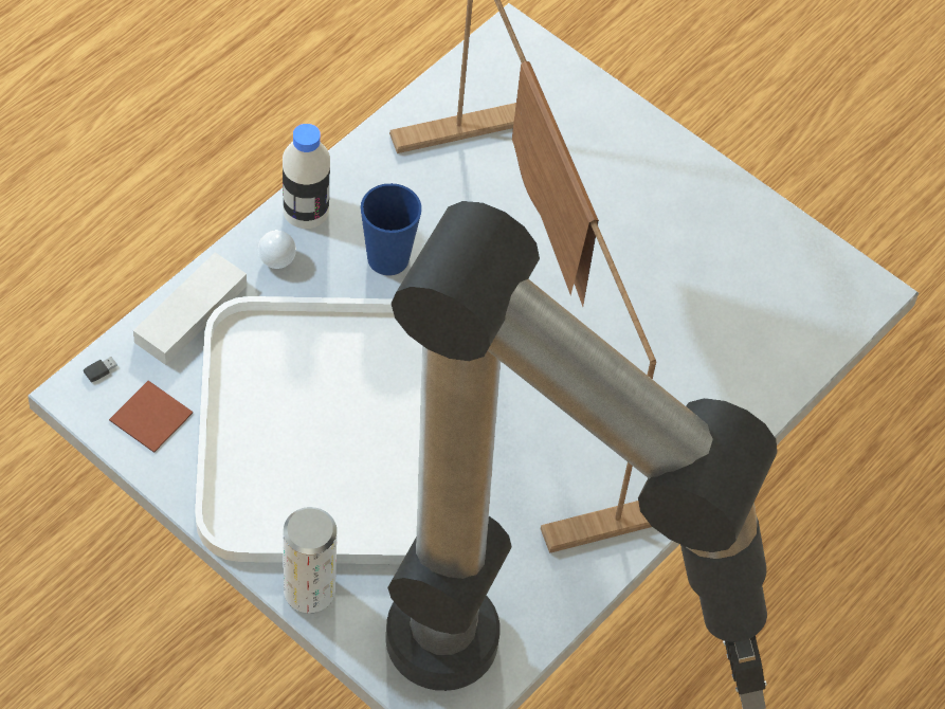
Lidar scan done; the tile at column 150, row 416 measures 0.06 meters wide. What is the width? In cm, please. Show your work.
Actual size ≈ 6.0 cm (your figure)
There's nothing to calculate: the width is 6.0 cm.
